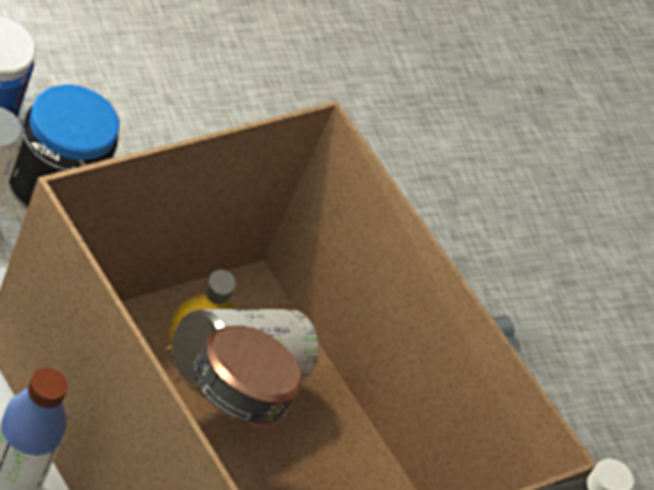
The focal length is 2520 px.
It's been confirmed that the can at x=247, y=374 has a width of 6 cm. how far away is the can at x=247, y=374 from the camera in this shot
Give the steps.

Real size ≈ 6.0 cm (from the question)
Edges: (204, 347), (290, 401)
Size in the image = √((290 - 204)² + (401 - 347)²) = 102 px
Depth = focal length × real size / size in the image = 2520 × 6.0 / 102 = 148.2 cm
